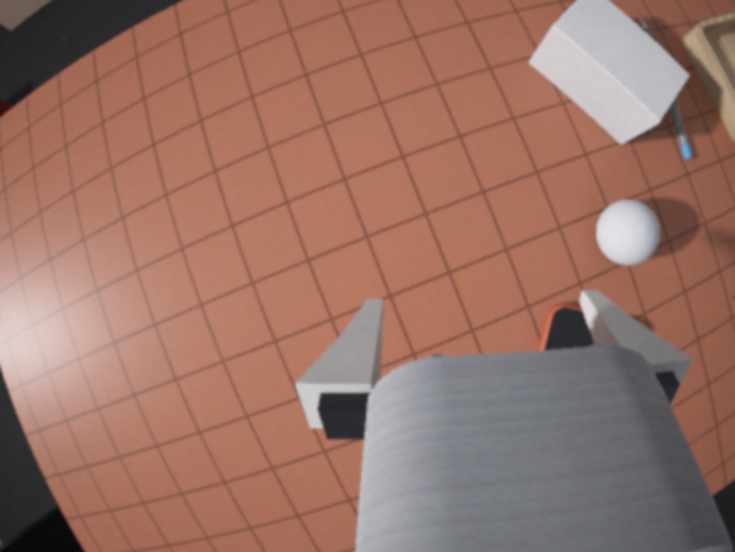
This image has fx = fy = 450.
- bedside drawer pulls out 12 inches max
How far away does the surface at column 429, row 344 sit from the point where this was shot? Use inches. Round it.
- 11 inches
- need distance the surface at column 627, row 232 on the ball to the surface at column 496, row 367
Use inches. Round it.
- 8 inches
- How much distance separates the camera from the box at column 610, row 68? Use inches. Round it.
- 9 inches
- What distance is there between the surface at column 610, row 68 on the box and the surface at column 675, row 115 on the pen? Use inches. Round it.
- 4 inches
